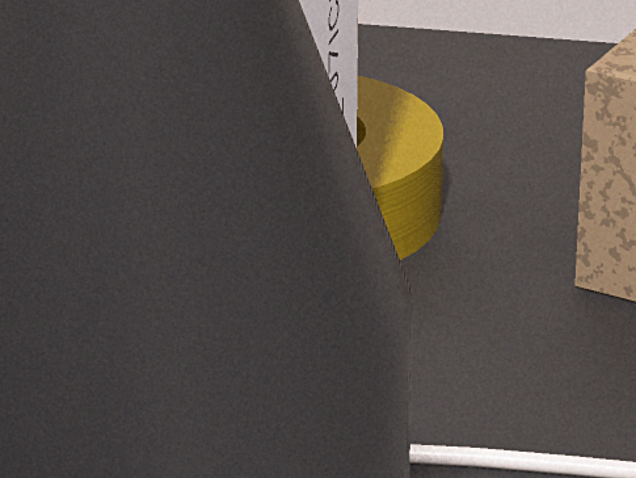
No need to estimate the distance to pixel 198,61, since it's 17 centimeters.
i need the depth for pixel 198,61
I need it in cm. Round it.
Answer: 17 centimeters.
